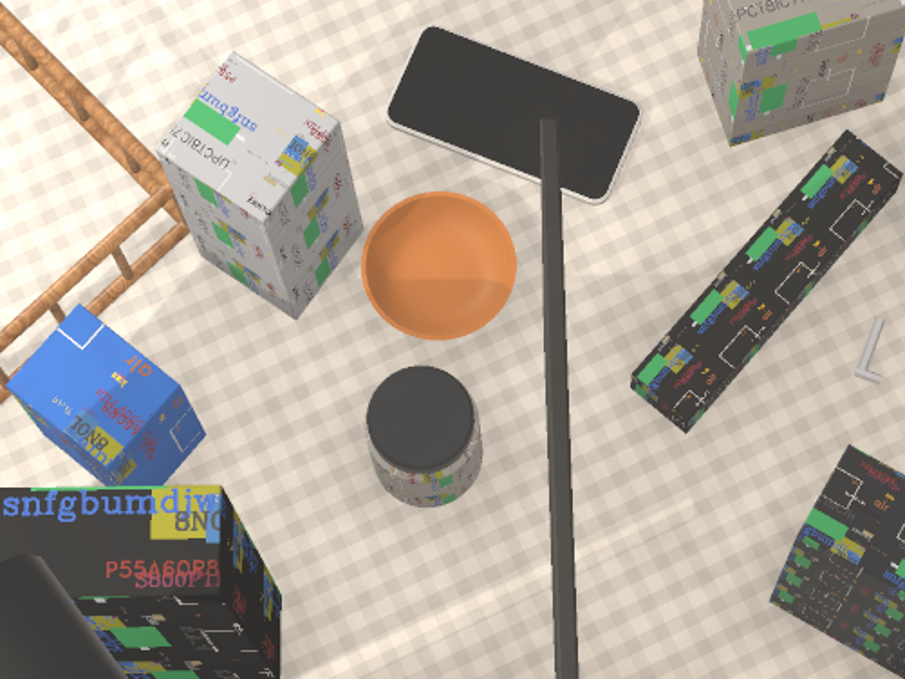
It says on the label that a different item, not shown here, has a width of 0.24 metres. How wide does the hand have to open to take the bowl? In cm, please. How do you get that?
Depth ≈ 169.0 cm
Endpoints: (362, 266), (515, 266)
Size in pixels = 515 - 362 = 153 px
Focal length ≈ 2800 px
Real size = depth * size in pixels / focal length = 169.0 * 153 / 2800 = 9.2 cm
